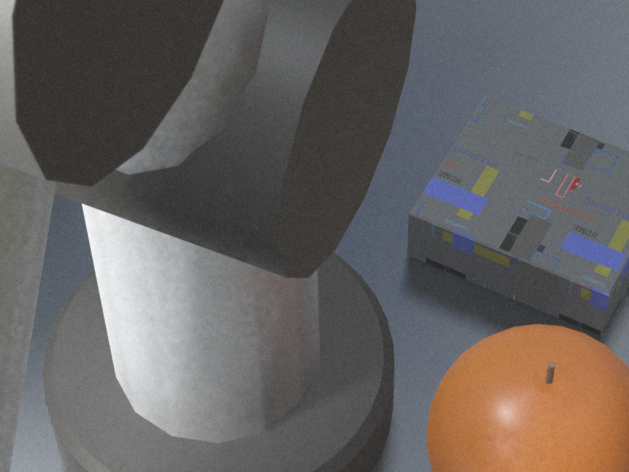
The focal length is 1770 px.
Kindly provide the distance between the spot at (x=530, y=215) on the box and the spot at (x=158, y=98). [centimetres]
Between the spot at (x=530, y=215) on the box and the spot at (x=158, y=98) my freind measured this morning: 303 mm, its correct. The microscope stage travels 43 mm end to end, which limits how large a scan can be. 30.3 cm
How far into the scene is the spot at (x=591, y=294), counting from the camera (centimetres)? 59.2 cm
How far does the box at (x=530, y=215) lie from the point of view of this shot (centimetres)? 60.8 cm
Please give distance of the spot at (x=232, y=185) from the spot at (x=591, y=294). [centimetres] 20.8 cm
